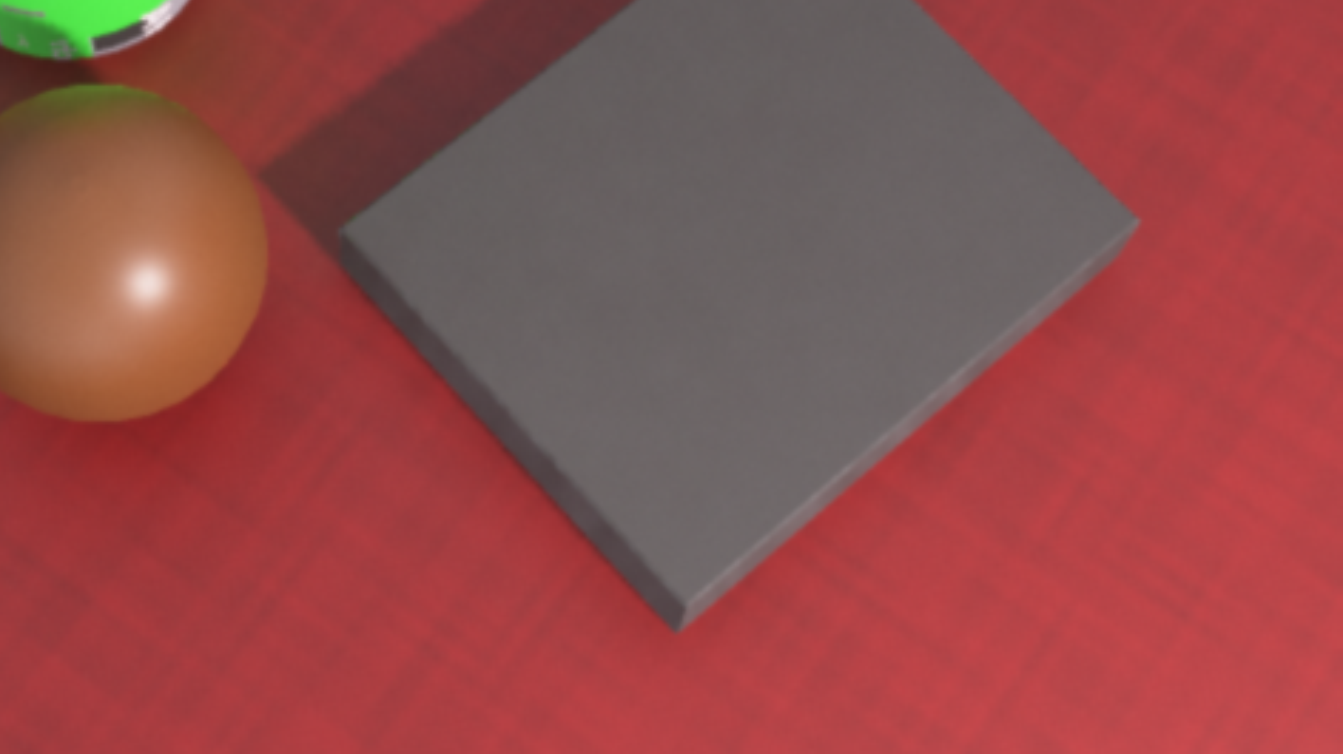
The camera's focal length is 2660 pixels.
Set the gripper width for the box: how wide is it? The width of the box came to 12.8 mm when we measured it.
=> 12.8 mm can't be right. It looks like about 12.8 centimetres.
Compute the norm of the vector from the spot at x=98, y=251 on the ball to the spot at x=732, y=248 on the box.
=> Approx. 13.2 centimetres
